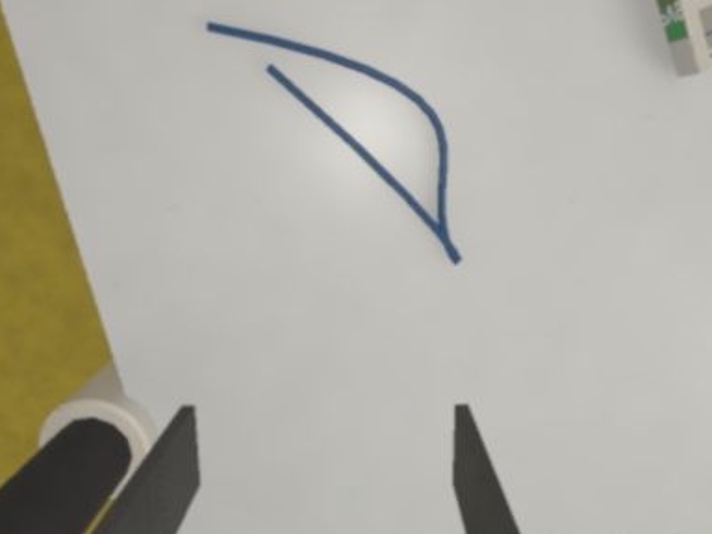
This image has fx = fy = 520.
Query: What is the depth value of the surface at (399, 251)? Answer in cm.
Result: around 39.6 cm
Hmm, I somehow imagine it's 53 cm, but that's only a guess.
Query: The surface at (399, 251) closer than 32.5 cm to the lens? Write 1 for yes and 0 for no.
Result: 0
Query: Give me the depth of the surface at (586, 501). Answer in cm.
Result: around 44.6 cm
